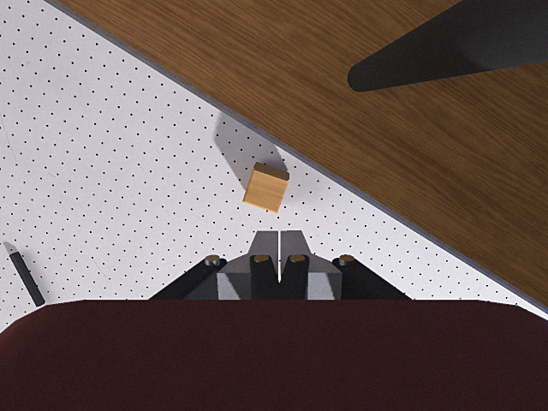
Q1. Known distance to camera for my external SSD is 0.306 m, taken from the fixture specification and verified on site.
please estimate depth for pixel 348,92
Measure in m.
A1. approximately 1.119 m

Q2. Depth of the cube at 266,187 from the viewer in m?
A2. approximately 0.22 m

